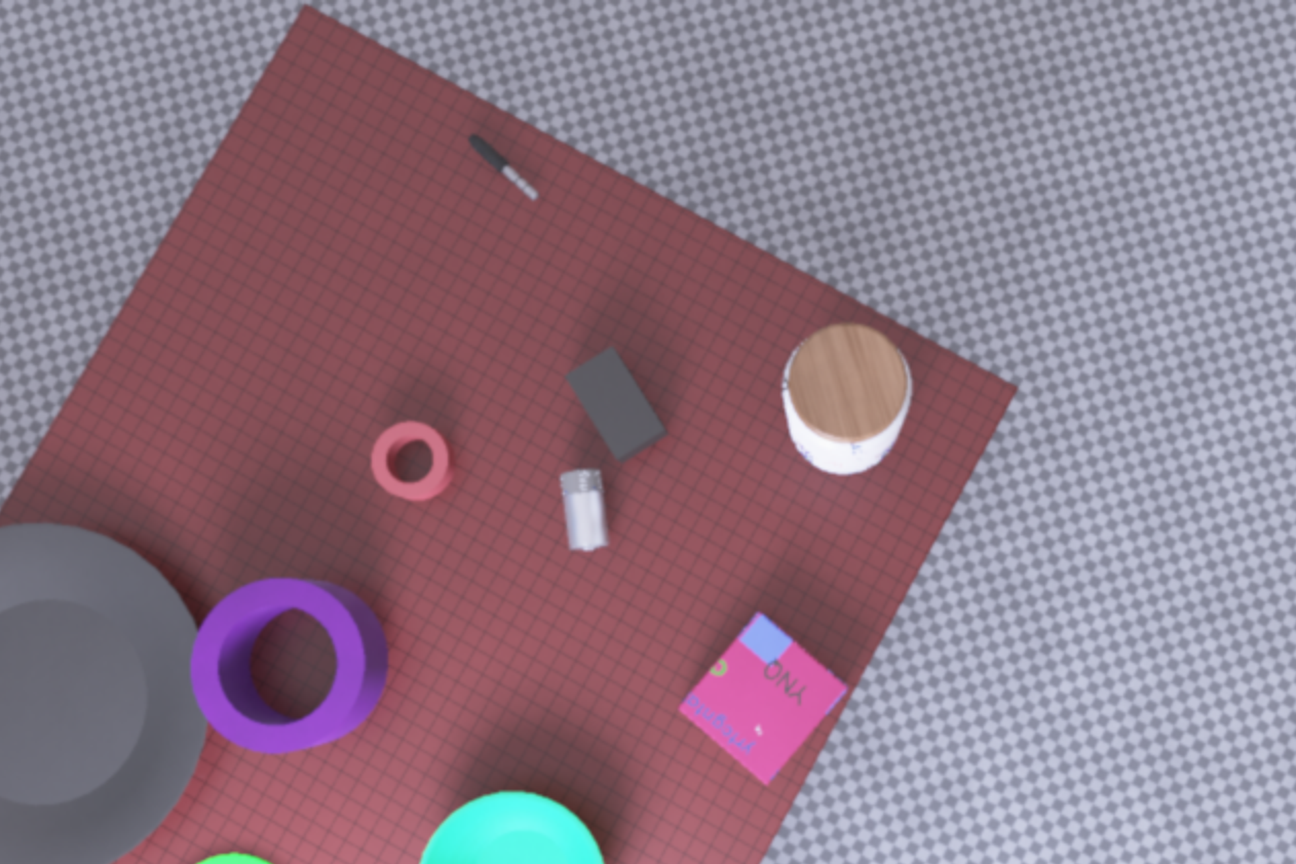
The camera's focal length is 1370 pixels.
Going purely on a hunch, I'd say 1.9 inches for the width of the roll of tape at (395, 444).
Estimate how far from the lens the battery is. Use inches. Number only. 35.2
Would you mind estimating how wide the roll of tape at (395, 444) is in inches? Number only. 2.2
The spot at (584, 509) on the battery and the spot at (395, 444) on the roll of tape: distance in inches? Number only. 5.4
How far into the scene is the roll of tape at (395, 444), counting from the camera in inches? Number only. 35.9
